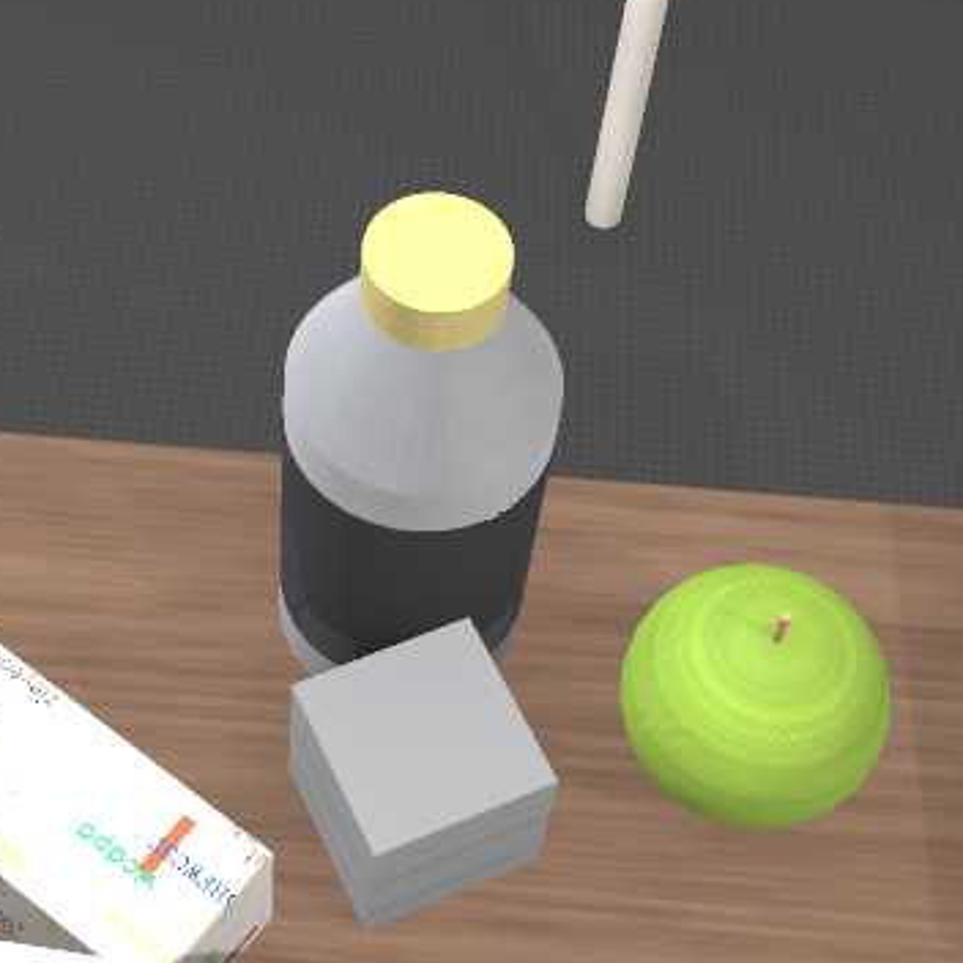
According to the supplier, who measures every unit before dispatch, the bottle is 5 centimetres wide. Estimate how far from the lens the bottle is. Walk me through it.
Physical span ≈ 5.0 cm (from the question)
Edge pixels: (282, 431), (553, 437)
Apparent span = sqrt((553 - 282)^2 + (437 - 431)^2) = 271 px
Focal length ≈ 2240 px
Depth = focal length * physical span / apparent span = 2240 * 5.0 / 271 = 41.3 cm
